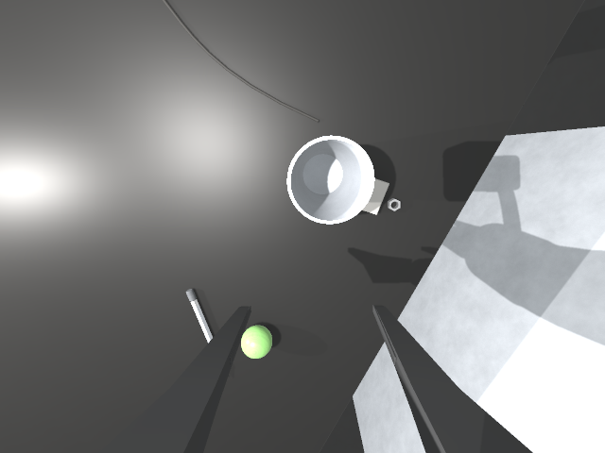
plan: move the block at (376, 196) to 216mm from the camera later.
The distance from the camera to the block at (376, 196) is 294mm.
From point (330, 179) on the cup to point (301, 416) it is 358mm.
